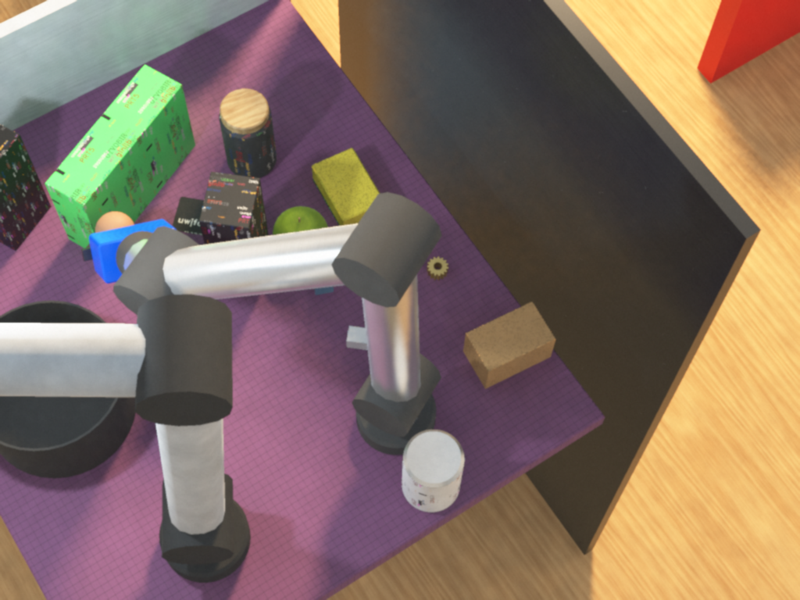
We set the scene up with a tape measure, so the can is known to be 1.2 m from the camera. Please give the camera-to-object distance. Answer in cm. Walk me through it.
Depth = 120.0 cm (given)
Answer: 120.0 cm
